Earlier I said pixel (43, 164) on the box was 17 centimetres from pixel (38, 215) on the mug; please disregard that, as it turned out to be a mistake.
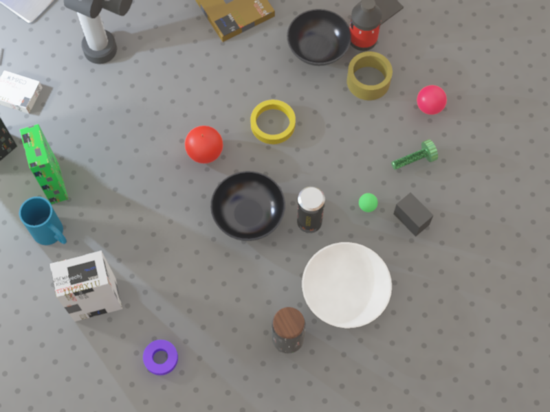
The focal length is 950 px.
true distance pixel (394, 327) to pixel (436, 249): 19 centimetres.
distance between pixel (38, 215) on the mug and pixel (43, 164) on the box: 18 centimetres.
